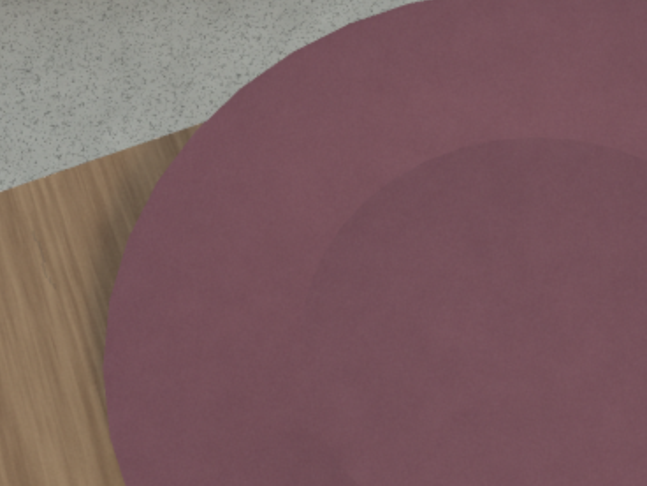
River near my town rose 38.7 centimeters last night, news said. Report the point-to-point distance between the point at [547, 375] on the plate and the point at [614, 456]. I'd say 3.2 centimeters.
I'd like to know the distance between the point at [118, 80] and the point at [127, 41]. About 7.7 centimeters, straight-line.
